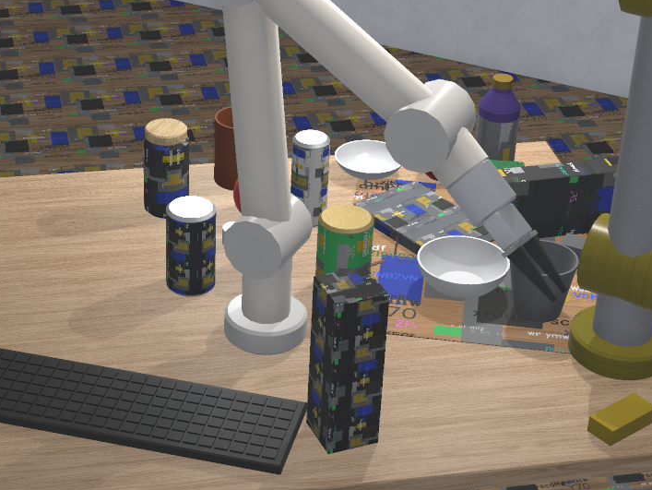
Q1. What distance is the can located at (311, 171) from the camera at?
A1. 233 cm

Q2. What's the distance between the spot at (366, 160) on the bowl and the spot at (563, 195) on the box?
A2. 34 cm

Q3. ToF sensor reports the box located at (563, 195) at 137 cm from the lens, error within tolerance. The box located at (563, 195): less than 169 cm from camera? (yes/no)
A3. yes

